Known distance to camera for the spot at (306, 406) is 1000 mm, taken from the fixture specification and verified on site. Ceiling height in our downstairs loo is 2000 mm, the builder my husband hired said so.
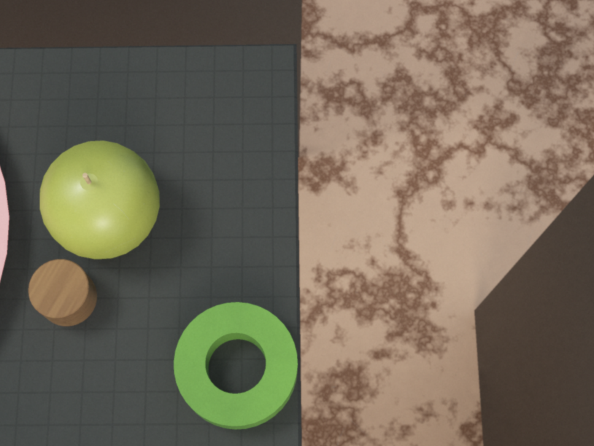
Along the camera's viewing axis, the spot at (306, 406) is 1000 mm out.
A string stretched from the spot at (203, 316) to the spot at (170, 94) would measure 104 mm.
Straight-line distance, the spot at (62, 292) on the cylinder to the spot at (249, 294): 75 mm.
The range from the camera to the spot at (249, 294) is 394 mm.
